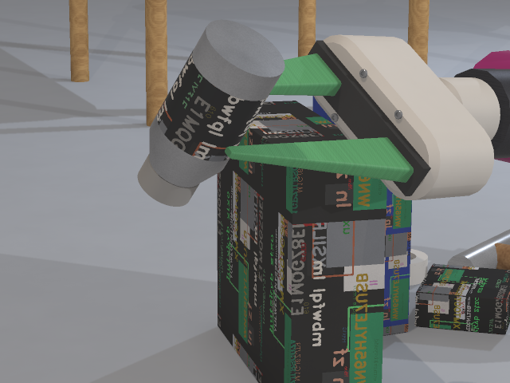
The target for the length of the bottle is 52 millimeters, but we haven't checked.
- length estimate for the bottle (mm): 99
